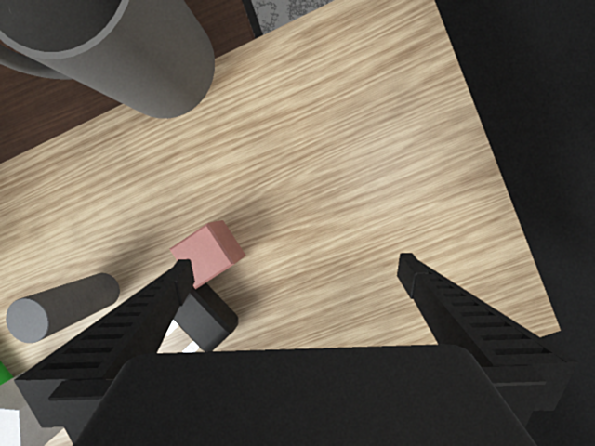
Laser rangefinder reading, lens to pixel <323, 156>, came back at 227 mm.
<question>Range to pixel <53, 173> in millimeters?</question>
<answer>247 mm</answer>
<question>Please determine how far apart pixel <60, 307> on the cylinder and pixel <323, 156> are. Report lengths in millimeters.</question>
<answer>216 mm</answer>
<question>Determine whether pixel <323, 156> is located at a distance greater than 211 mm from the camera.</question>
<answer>yes</answer>
